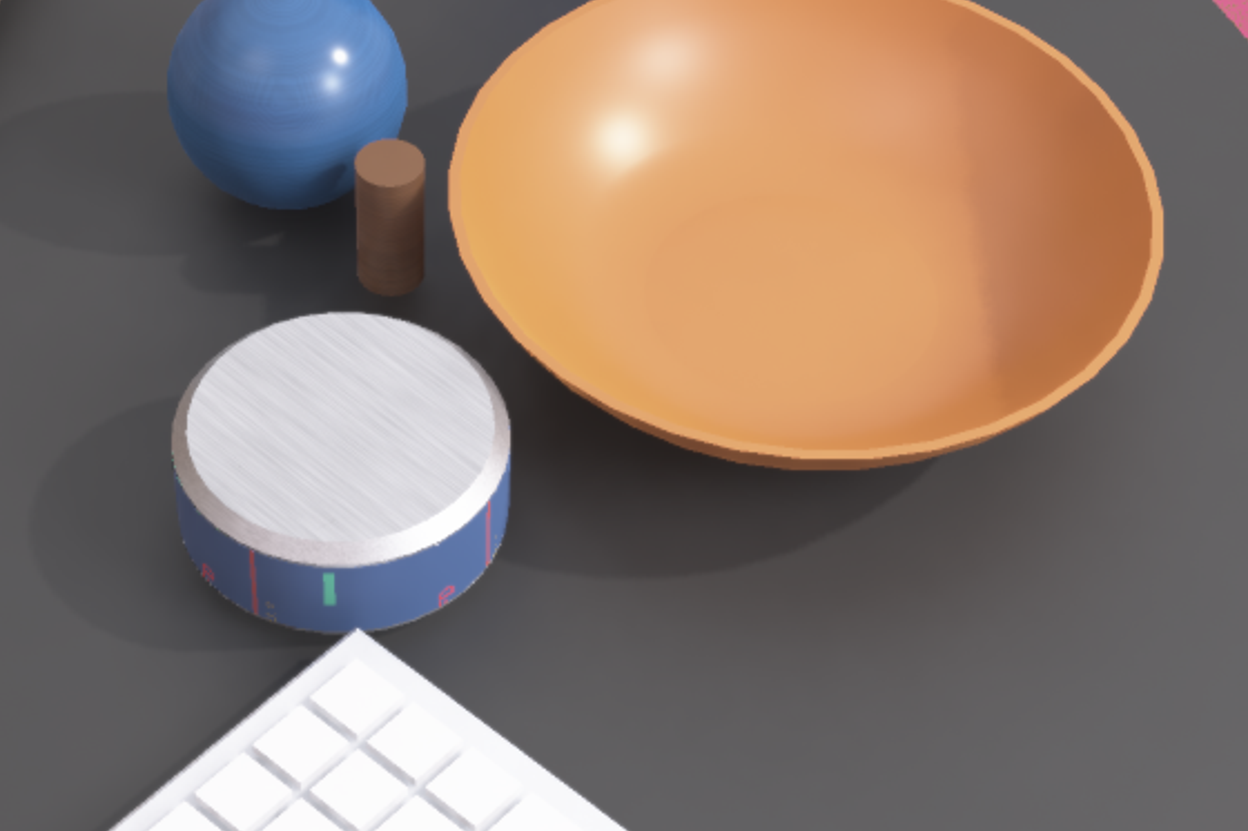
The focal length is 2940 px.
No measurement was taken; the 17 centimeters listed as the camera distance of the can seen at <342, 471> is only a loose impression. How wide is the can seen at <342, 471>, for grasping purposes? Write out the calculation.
Depth ≈ 72.6 cm
Edges: (174, 472), (509, 472)
Size in the image = 509 - 174 = 335 px
Physical size = depth * size in the image / focal length = 72.6 * 335 / 2940 = 8.3 cm
